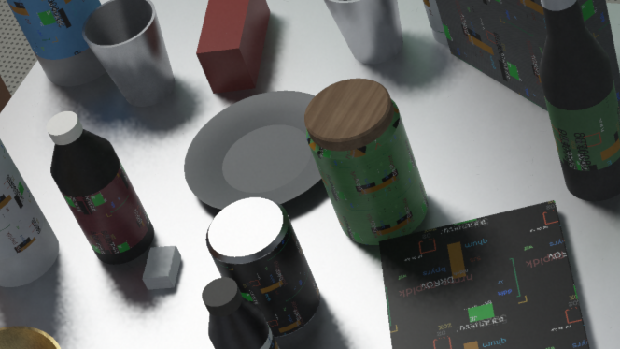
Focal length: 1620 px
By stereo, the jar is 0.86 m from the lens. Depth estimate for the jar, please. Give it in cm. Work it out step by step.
Distance from the camera ≈ 86.0 cm (from the question)
There's nothing to calculate: the depth is 86.0 cm.
